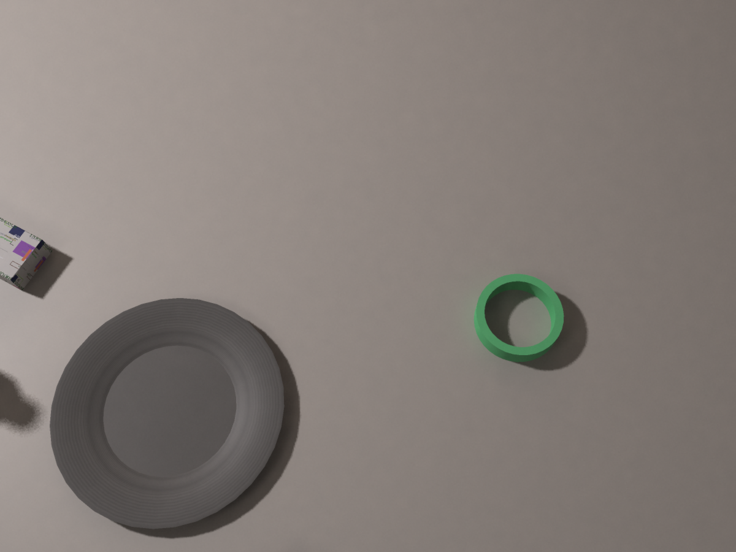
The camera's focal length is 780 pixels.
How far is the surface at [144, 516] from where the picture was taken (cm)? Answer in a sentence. The surface at [144, 516] sits 77.2 cm from the camera.
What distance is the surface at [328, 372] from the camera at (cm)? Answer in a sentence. The surface at [328, 372] sits 84.2 cm from the camera.
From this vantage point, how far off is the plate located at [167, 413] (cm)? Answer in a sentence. The range from the camera to the plate located at [167, 413] is 82.3 cm.
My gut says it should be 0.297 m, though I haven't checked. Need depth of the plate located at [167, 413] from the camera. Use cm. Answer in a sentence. The range from the camera to the plate located at [167, 413] is 82.3 cm.
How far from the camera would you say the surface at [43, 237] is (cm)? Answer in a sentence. The surface at [43, 237] is at a depth of 91.6 cm.
